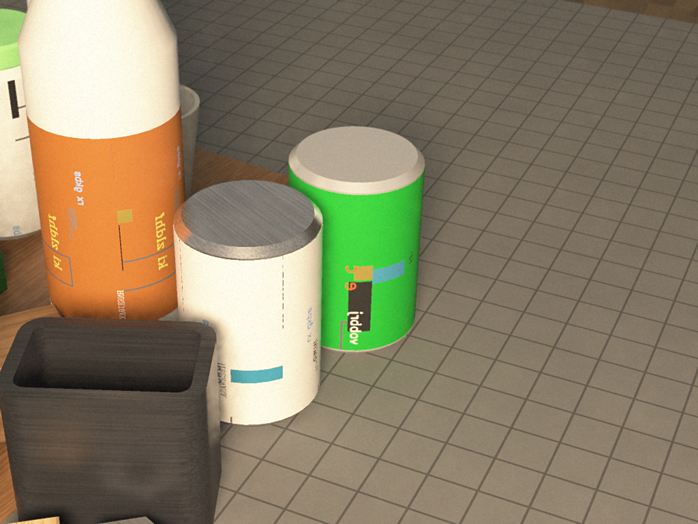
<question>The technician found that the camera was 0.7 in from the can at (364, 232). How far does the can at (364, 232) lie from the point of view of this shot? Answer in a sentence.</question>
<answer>I think there's been a mix-up: it looks like 25.4 in, not 0.7 in.</answer>
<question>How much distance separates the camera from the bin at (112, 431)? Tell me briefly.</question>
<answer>Estimated at 21 in.</answer>
